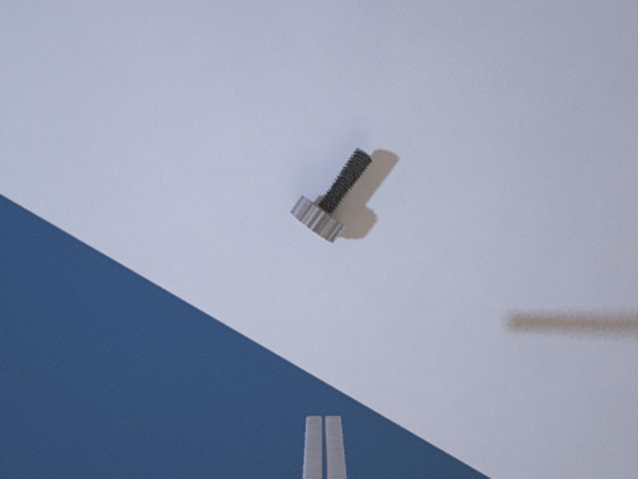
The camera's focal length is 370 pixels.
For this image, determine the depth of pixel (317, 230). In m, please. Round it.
About 0.19 metres.

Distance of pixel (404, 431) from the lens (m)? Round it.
About 1.02 metres.

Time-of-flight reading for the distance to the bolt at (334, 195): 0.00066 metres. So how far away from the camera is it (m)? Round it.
That 0.00066 metres doesn't fit this picture. I'd estimate 0.19 metres.

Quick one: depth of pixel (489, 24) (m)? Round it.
About 0.2 metres.

